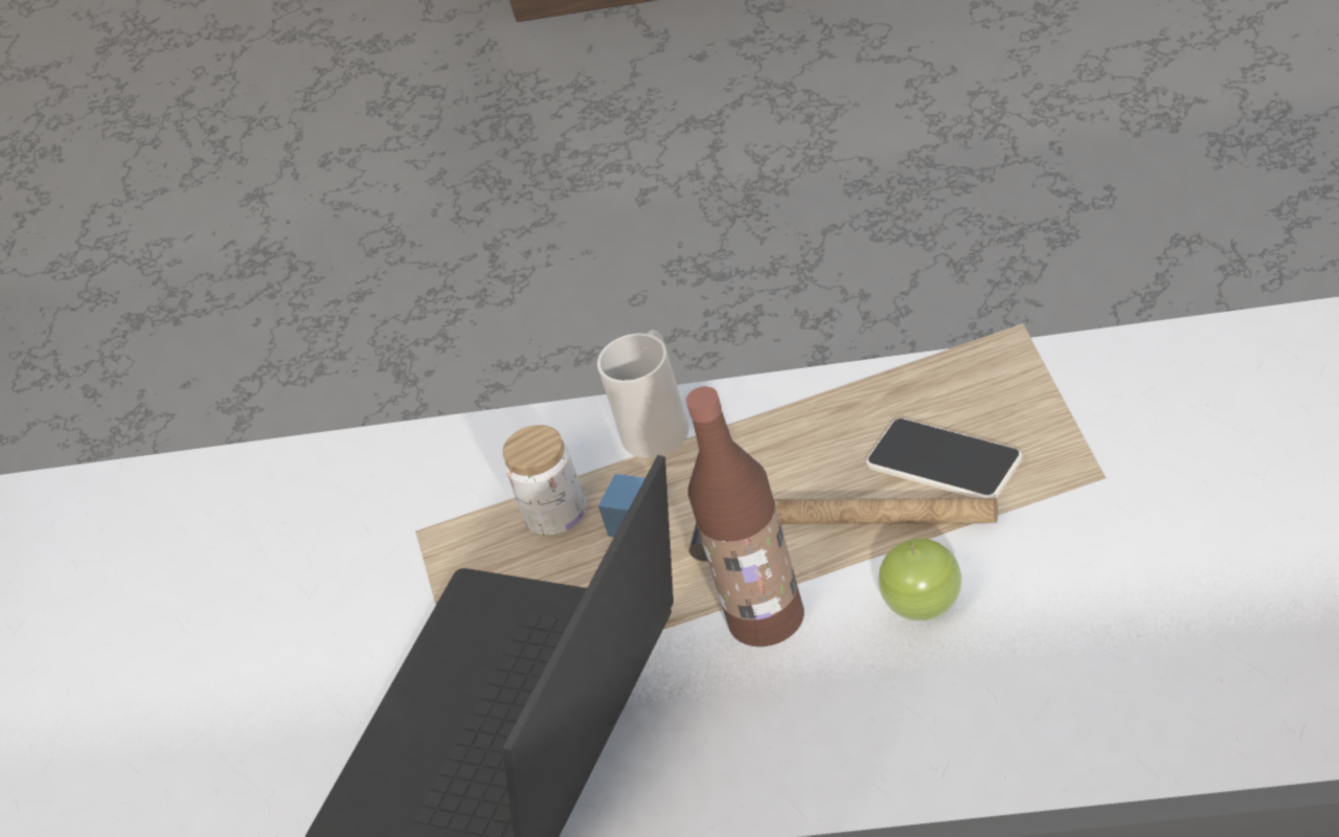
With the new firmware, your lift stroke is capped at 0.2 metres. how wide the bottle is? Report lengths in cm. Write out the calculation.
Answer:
Distance from the camera ~ 281.0 cm
Edges: (697, 527), (774, 504)
Size in the image = sqrt((774 - 697)**2 + (527 - 504)**2) = 80 px
Focal length ~ 3030 px
Real size = distance from the camera * size in the image / focal length = 281.0 * 80 / 3030 = 7.4 cm
